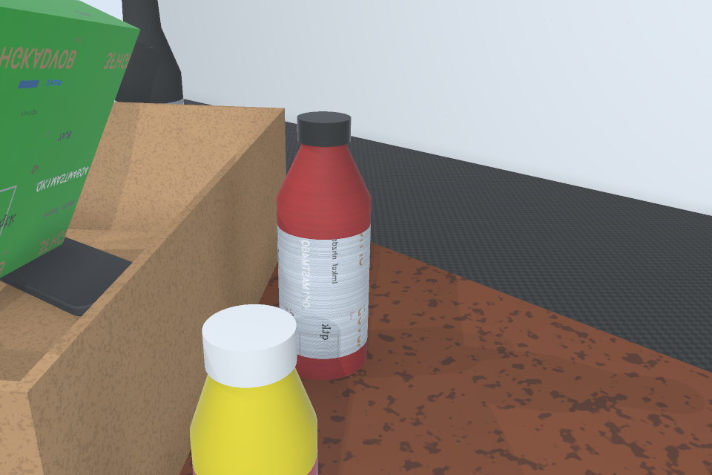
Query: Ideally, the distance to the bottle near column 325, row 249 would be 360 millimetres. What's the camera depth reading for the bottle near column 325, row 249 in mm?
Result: Approximately 369 millimetres
